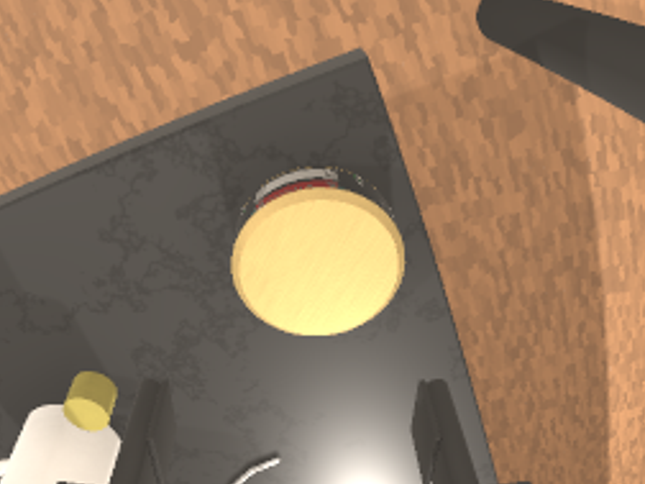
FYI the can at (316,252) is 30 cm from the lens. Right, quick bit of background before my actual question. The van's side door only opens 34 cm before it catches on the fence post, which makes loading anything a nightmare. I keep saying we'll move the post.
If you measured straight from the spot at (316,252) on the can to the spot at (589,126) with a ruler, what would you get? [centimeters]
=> 95.7
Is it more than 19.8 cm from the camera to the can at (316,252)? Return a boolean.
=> True
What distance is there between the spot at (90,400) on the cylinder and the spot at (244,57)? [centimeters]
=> 72.4
